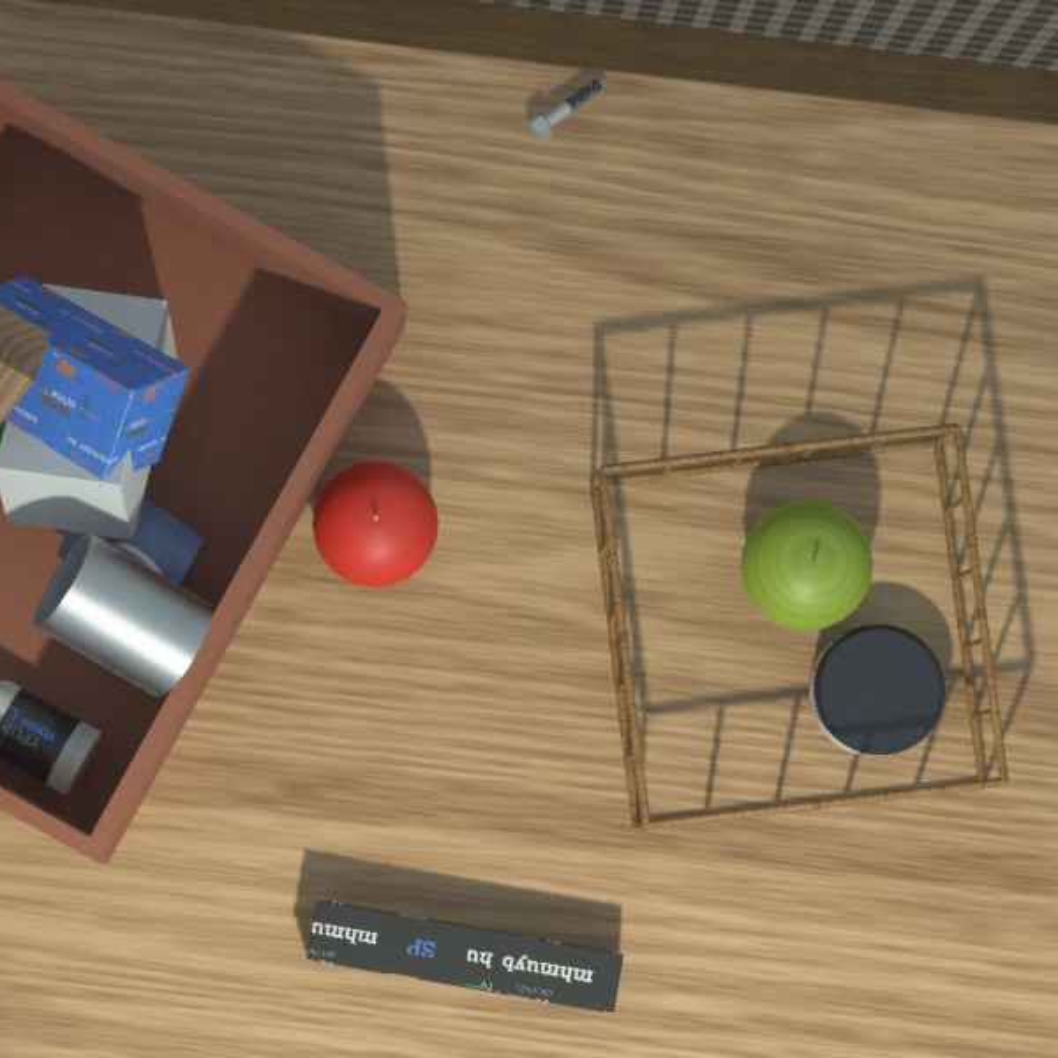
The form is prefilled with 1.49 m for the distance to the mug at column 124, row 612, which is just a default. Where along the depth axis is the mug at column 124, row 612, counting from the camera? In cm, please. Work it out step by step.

Actual size: about 7.3 cm
Opposite edges: (96, 662), (155, 562)
Size in the image = sqrt((155 - 96)^2 + (662 - 562)^2) = 116 px
Focal length: about 4040 px
Distance = focal length * actual size / size in the image = 4040 * 7.3 / 116 = 254.2 cm
